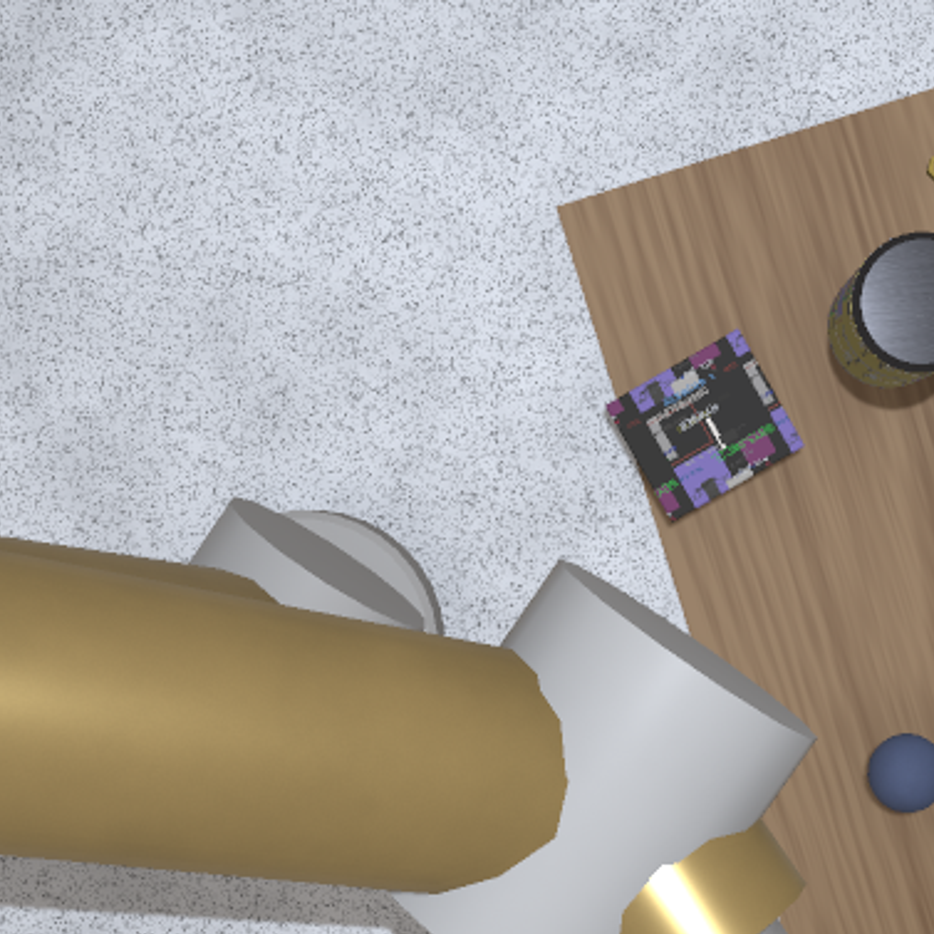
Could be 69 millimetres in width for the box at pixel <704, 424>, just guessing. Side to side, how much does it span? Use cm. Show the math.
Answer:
Distance ≈ 84.0 cm
Endpoints: (640, 462), (771, 387)
Size in pixels = √((771 - 640)² + (462 - 387)²) = 151 px
Focal length ≈ 1580 px
Physical size = distance × size in pixels / focal length = 84.0 × 151 / 1580 = 8.0 cm
